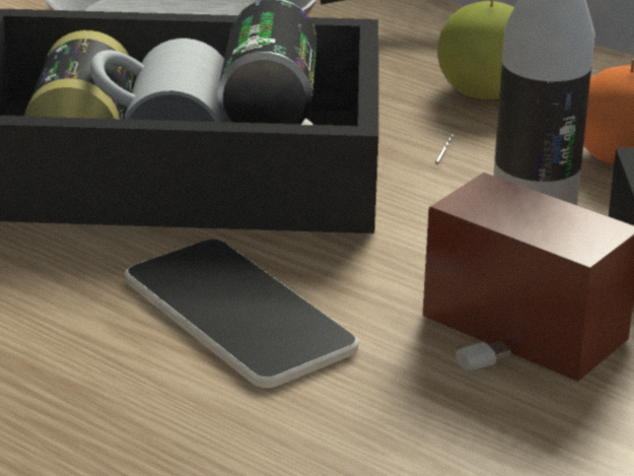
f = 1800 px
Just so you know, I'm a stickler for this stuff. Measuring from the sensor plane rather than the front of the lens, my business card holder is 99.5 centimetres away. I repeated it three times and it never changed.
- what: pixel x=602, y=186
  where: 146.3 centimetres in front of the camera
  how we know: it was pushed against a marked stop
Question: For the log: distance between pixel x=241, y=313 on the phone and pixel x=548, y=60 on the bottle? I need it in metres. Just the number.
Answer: 0.293

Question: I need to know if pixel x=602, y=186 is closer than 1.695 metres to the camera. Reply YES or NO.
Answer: YES

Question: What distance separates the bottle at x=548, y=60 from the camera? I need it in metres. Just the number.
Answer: 1.322

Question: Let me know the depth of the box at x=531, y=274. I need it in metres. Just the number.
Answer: 1.207

